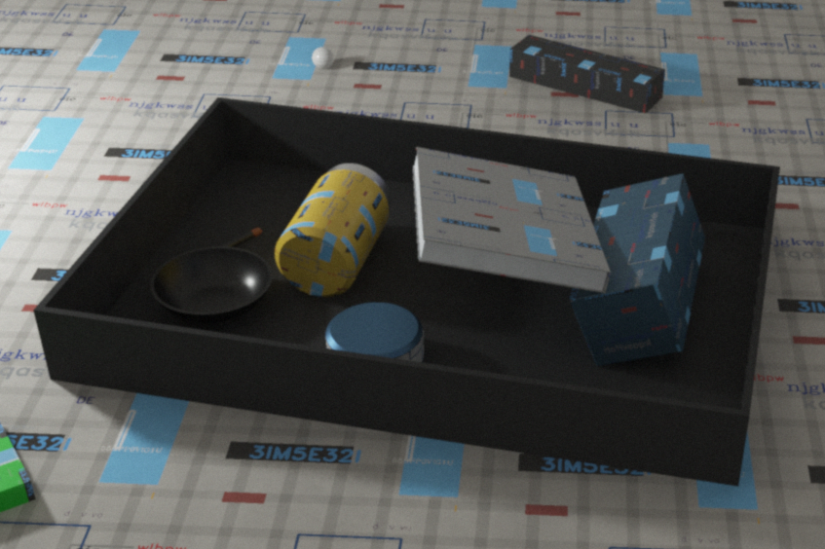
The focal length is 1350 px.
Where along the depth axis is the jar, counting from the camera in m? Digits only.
1.24
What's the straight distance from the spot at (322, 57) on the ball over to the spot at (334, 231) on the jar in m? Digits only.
0.49
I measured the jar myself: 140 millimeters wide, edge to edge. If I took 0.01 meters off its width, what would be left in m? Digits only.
0.13
